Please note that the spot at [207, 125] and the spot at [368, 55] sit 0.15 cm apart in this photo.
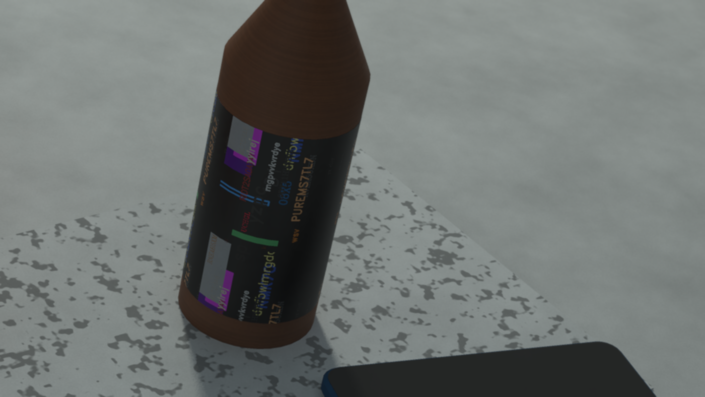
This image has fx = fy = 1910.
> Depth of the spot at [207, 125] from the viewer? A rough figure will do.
~1.06 m
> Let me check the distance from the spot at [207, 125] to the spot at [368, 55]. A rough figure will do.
That 0.15 cm doesn't fit this picture. I'd estimate 0.15 m.
